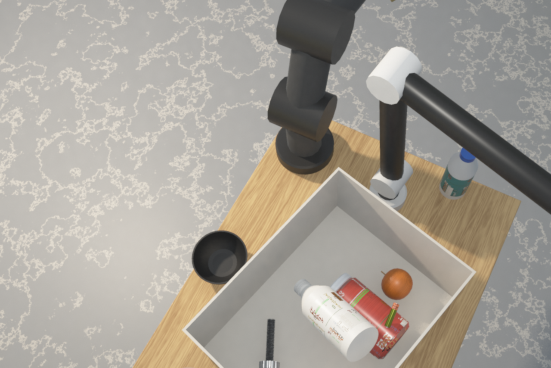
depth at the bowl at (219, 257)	120.9 centimetres
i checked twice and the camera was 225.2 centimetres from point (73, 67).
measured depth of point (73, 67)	225.2 centimetres
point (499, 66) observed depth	211.4 centimetres
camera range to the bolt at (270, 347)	105.5 centimetres
